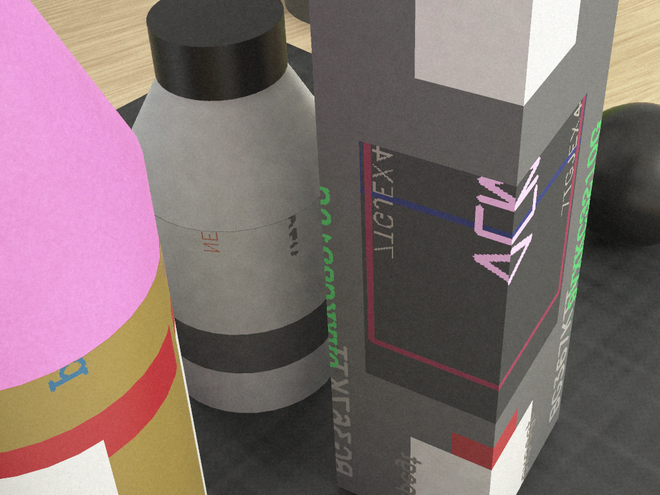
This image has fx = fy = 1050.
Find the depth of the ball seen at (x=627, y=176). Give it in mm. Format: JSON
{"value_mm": 294}
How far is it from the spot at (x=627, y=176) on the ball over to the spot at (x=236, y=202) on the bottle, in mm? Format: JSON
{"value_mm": 121}
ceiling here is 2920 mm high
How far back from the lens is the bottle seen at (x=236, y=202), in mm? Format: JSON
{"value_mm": 232}
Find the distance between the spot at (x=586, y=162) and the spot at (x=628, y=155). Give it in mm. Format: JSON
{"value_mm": 89}
